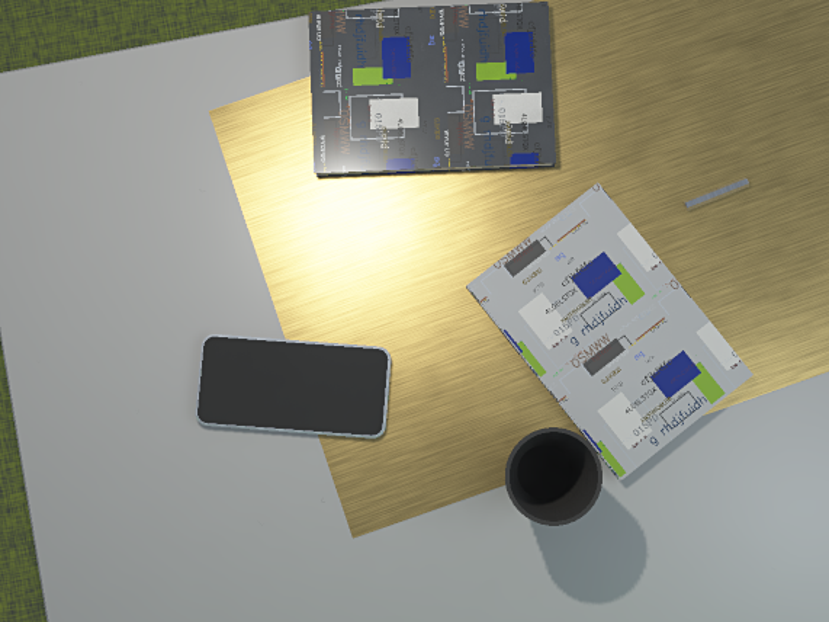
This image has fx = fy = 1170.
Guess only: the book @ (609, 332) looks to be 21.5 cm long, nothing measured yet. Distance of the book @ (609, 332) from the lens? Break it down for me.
True size ≈ 18.8 cm
Opposite edges: (532, 234), (686, 427)
Size in pixels = √((686 − 532)² + (427 − 234)²) = 247 px
Depth = focal length × true size / size in pixels = 1170 × 18.8 / 247 = 89.1 cm
